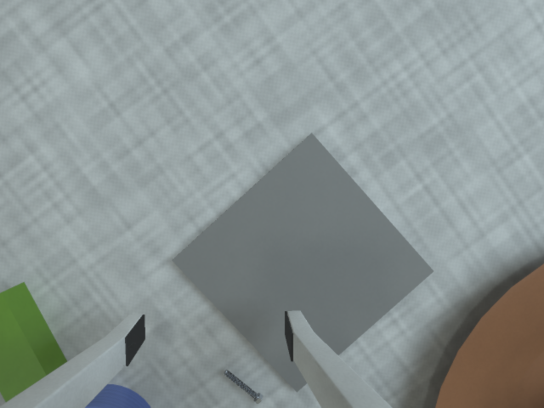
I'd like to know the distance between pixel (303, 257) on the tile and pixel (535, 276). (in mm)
~108 mm
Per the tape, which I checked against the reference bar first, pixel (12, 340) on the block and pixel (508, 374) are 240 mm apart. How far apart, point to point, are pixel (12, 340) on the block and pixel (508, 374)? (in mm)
Straight line: 240 mm.
